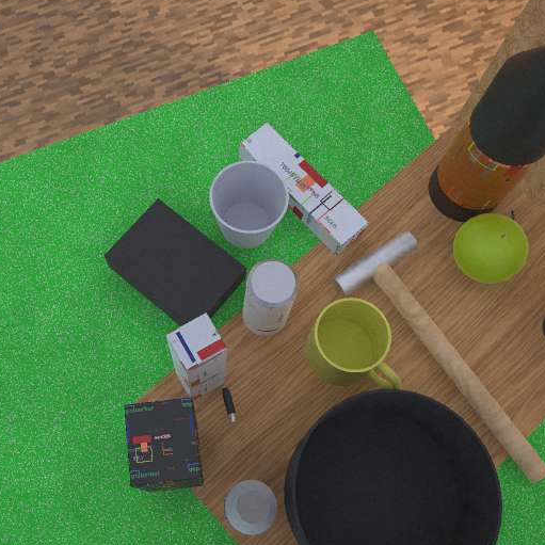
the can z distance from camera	28.9 inches
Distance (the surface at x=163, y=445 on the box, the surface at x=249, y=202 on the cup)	15 inches
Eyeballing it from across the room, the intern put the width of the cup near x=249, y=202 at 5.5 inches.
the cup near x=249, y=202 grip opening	3.8 inches
